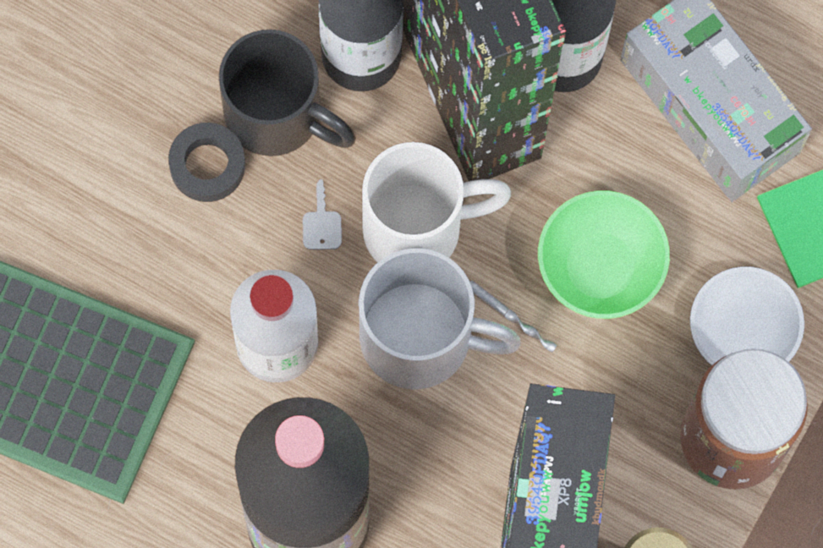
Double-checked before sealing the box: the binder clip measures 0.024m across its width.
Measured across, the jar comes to 0.08m.
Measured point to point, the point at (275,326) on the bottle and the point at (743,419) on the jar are 0.33m apart.
